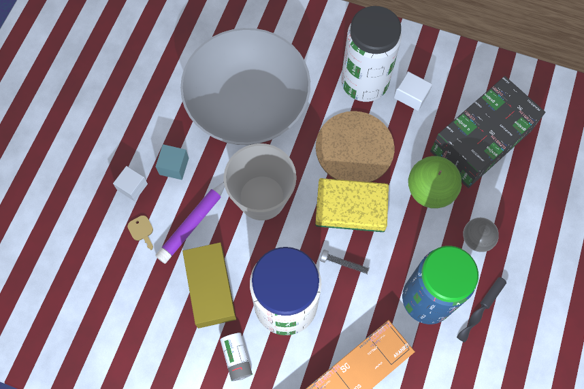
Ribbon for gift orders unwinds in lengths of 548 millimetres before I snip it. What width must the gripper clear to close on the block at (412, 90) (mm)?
about 40 millimetres
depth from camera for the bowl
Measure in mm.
about 1056 millimetres
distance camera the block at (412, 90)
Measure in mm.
about 1020 millimetres
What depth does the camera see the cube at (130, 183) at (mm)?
about 977 millimetres
